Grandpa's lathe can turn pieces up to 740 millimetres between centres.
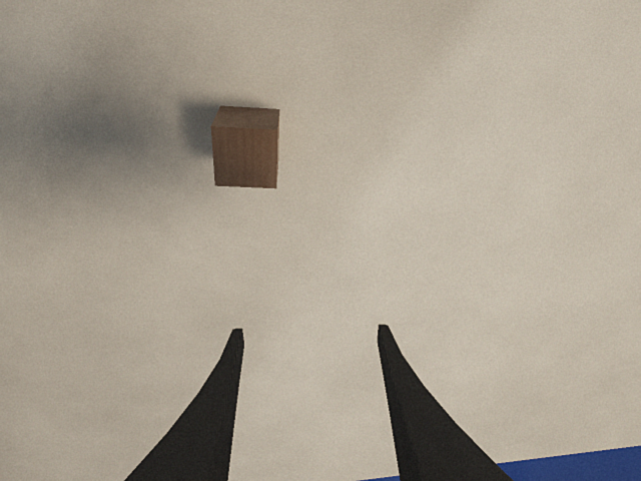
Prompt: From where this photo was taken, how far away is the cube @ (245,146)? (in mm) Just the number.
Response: 149

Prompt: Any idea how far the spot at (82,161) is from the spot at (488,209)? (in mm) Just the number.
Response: 169

